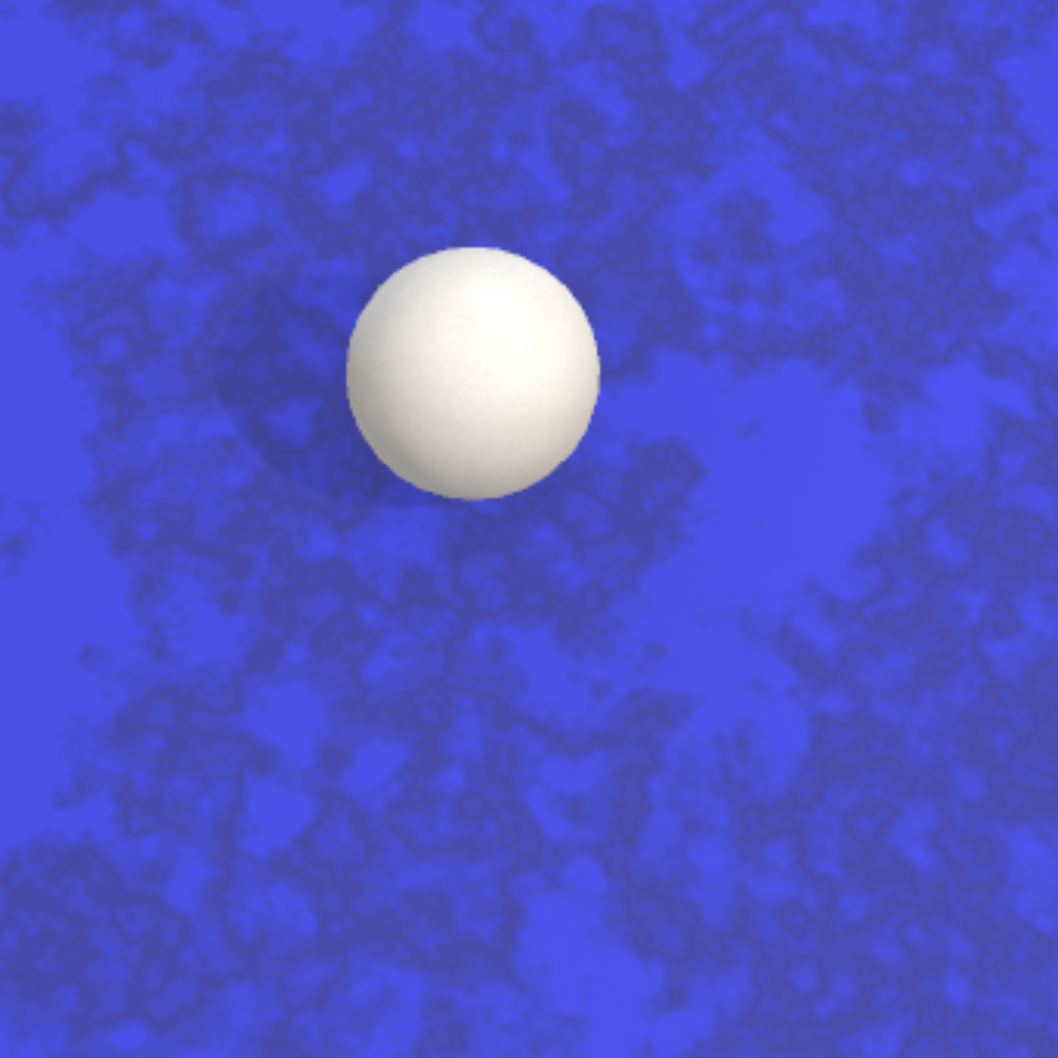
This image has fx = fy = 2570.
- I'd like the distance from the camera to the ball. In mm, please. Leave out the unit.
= 307
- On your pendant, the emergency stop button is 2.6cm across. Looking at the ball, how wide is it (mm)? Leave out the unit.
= 31
